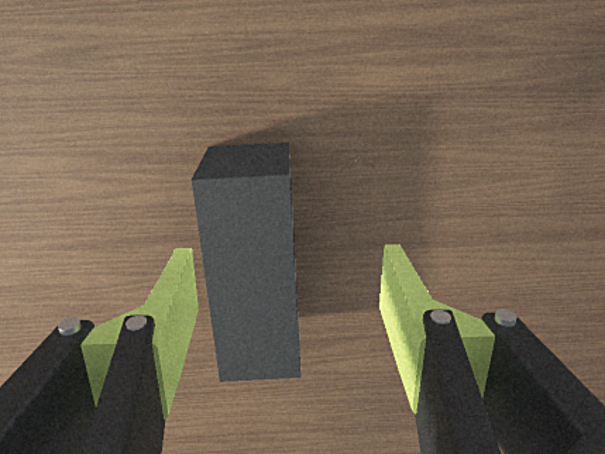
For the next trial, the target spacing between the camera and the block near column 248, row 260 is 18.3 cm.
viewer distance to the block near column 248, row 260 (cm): 20.2
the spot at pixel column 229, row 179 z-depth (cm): 18.5
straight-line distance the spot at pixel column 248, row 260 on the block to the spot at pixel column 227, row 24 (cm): 10.5
